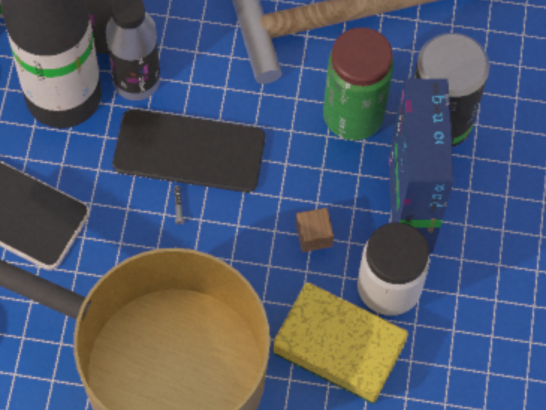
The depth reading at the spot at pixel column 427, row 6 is 1.7 meters.
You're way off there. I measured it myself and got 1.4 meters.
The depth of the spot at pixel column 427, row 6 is 1.4 meters.
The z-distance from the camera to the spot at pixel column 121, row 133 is 1.3 meters.
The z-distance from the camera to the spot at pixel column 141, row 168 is 1.3 meters.
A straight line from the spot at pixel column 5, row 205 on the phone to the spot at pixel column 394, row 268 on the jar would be 0.3 meters long.
